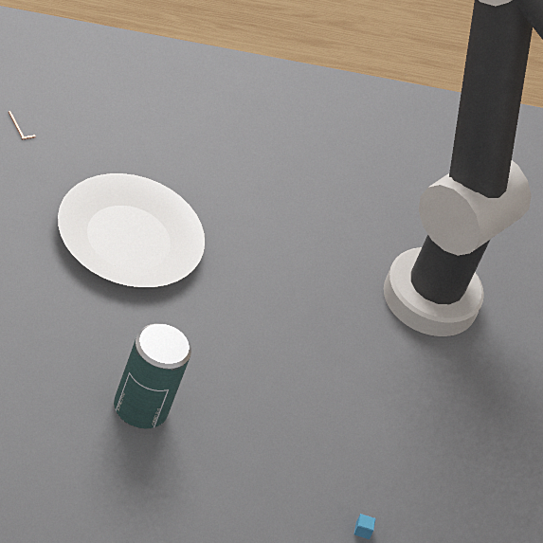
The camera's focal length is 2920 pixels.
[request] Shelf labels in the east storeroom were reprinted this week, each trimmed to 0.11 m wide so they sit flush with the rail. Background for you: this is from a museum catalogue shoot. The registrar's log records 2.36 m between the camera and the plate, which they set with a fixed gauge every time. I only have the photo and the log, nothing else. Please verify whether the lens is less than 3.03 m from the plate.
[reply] Yes
